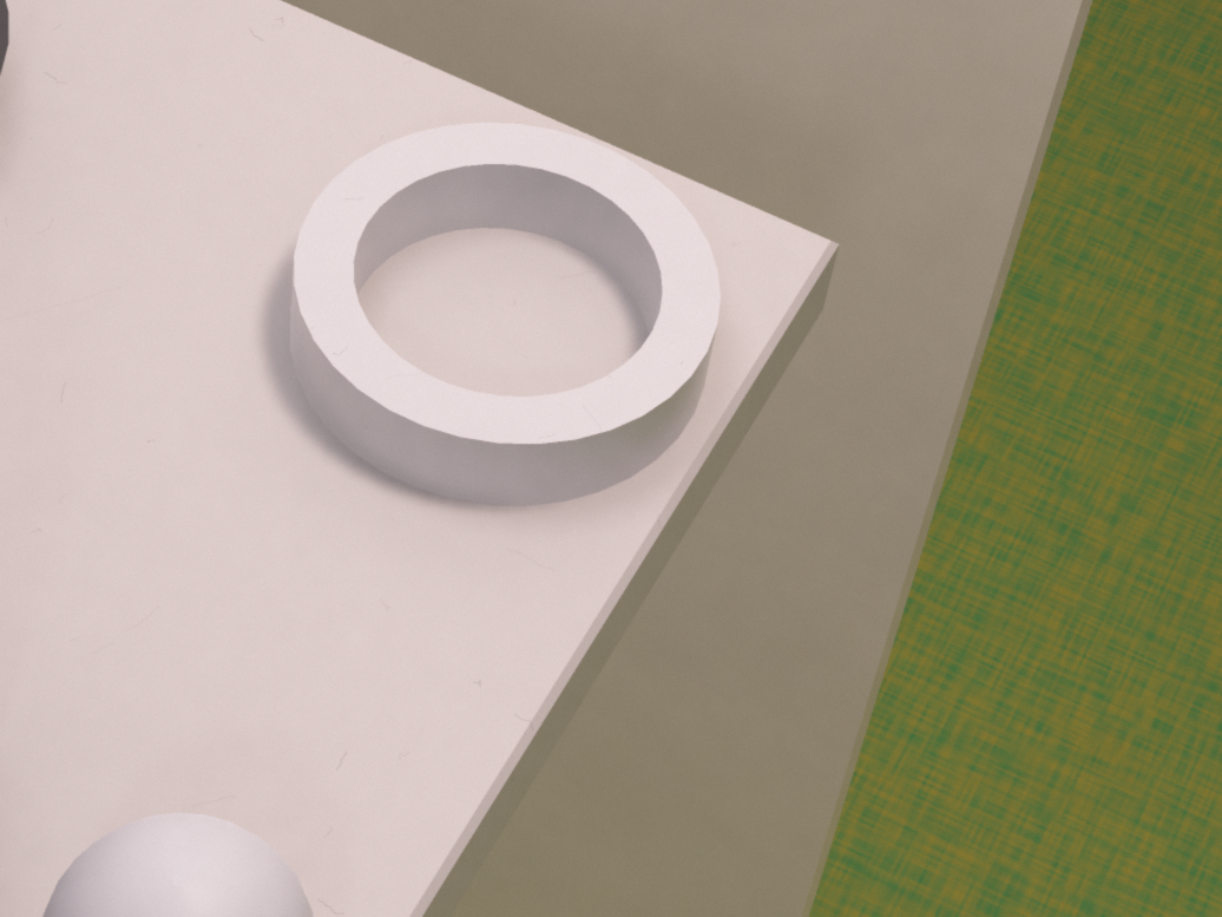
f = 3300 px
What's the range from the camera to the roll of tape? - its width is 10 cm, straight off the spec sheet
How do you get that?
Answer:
Actual span ≈ 10.0 cm (as stated)
Endpoints: (292, 279), (711, 349)
Span in the image = sqrt((711 - 292)^2 + (349 - 279)^2) = 425 px
Distance = focal length * actual span / span in the image = 3300 * 10.0 / 425 = 77.6 cm
